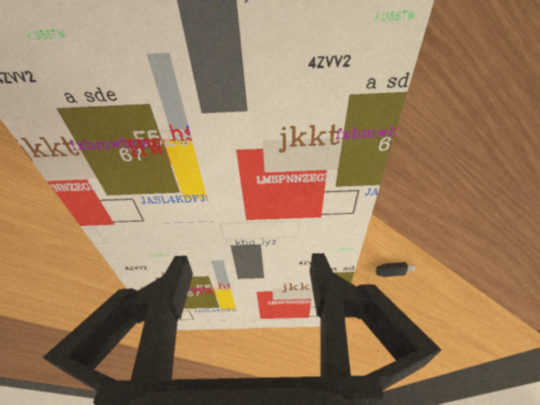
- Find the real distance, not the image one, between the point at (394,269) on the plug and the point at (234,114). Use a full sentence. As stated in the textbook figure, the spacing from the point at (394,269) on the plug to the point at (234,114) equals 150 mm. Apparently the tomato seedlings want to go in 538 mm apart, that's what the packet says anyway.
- From the point at (394,269) on the plug to the point at (234,114) it is 150 mm.
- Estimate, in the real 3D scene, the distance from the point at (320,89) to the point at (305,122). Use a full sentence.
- The segment joining the point at (320,89) and the point at (305,122) has a length of 15 mm.
